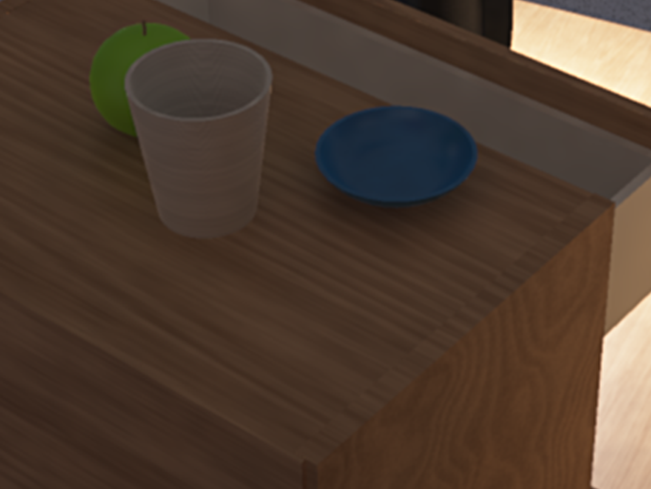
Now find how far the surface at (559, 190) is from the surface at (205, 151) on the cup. 23.4 centimetres
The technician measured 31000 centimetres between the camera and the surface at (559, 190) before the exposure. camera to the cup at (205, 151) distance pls 118.7 centimetres
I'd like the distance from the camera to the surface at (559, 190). About 127 centimetres, going by the photo. Is 31000 centimetres a typo?
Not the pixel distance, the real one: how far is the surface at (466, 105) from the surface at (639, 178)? 16.5 centimetres
